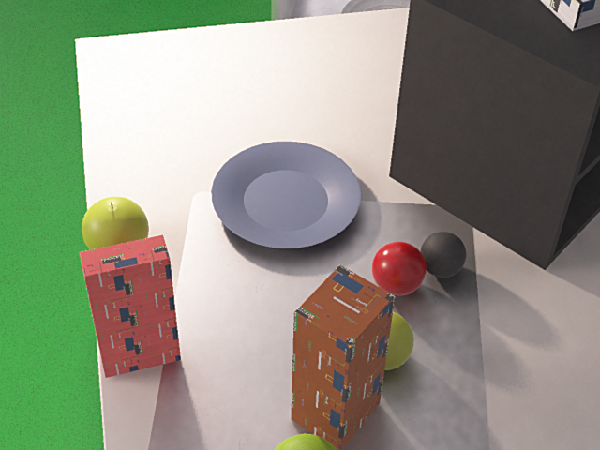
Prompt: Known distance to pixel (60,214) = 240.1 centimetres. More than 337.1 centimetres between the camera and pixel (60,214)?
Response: nope

